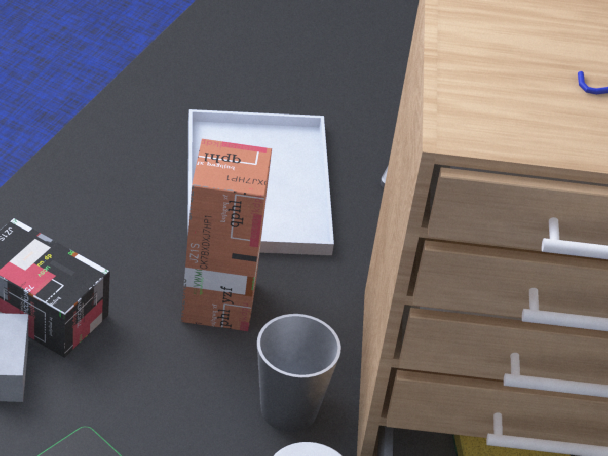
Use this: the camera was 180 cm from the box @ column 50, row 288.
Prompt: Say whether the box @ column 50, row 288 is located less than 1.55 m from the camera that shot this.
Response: No.

